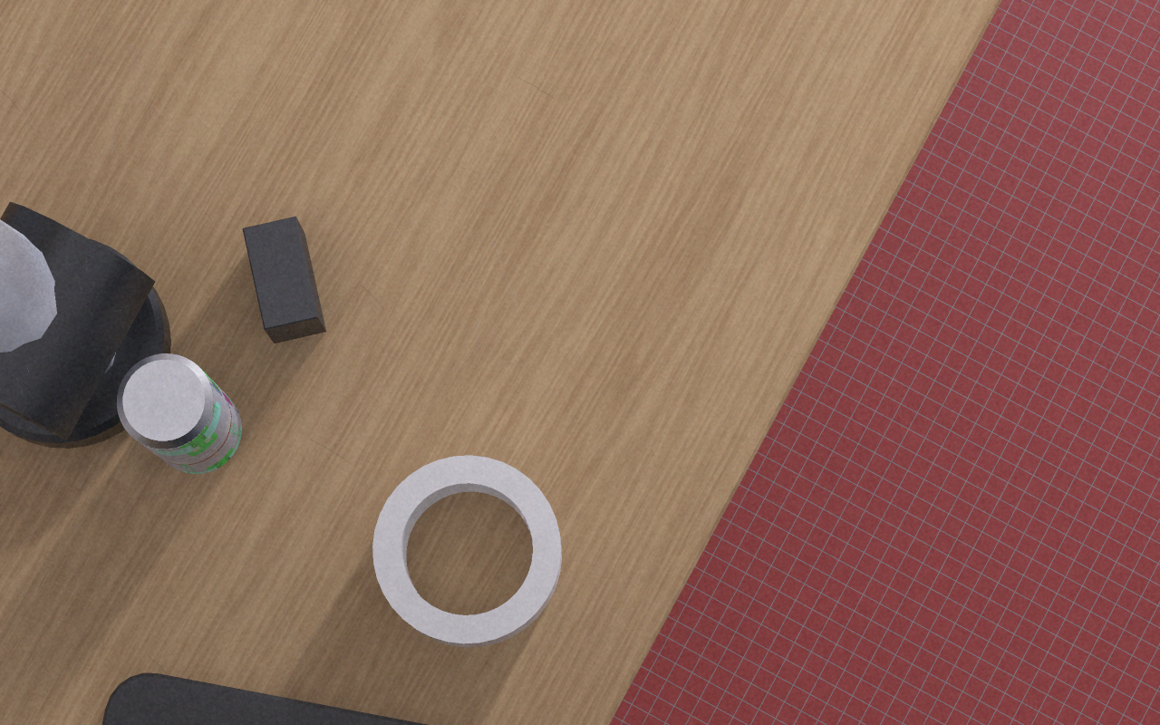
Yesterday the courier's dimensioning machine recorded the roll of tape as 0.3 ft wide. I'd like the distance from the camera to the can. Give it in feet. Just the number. 4
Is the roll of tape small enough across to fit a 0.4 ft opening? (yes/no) Yes.
